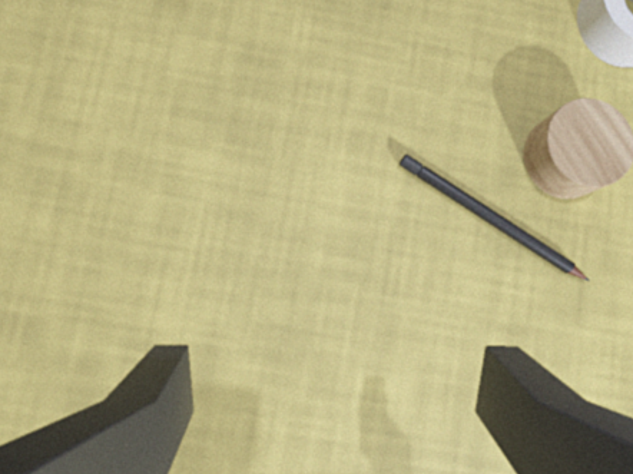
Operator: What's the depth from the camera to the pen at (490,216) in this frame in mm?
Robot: 208
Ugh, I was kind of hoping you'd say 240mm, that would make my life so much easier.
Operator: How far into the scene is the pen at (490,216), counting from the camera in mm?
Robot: 208
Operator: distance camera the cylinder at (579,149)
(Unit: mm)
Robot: 205
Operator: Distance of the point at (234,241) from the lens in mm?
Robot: 200
